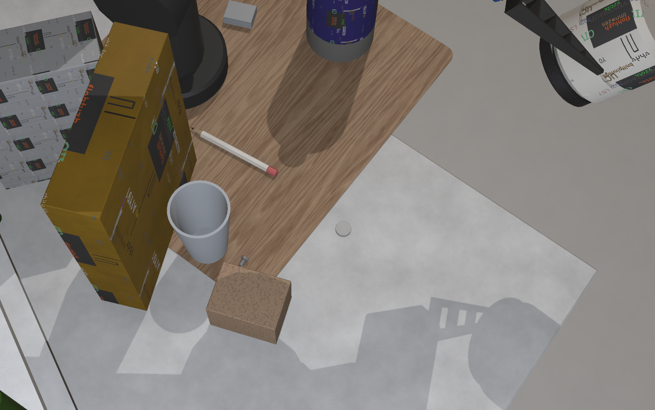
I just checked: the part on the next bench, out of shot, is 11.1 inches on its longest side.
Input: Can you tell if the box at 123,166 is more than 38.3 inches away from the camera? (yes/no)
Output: No
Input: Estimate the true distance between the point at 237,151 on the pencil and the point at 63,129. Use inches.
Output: 8.2
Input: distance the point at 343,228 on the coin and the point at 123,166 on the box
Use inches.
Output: 13.1
